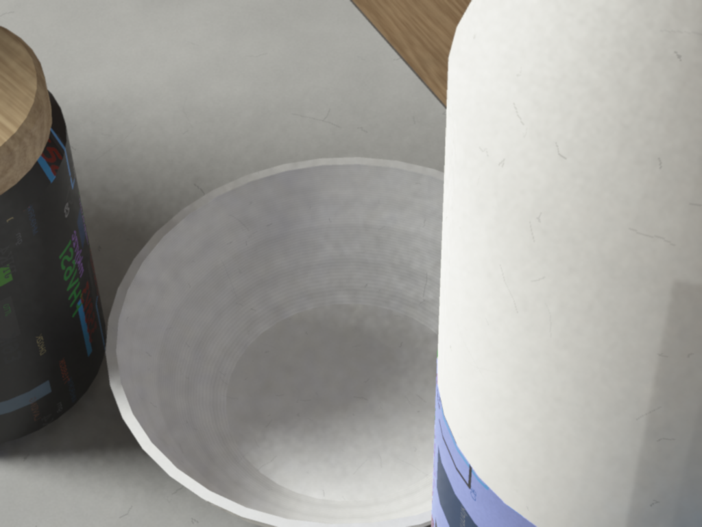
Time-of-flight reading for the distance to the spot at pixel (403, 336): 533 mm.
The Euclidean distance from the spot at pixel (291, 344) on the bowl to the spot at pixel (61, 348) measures 75 mm.
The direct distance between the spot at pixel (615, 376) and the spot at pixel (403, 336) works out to 266 mm.
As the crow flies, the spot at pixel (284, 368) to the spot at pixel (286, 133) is 106 mm.
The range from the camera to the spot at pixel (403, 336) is 533 mm.
